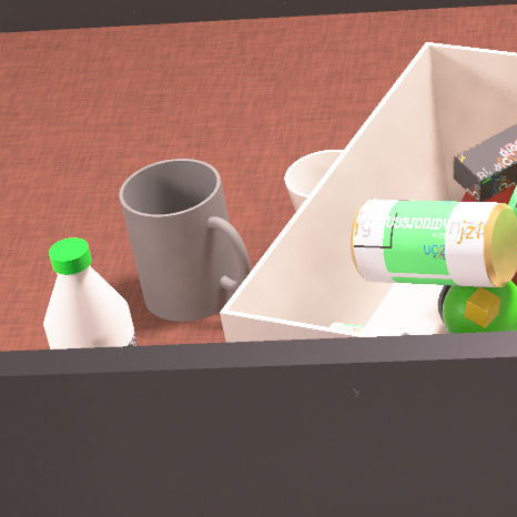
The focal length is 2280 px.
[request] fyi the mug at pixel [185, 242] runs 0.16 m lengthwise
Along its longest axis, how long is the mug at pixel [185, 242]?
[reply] It's 0.16 m long.
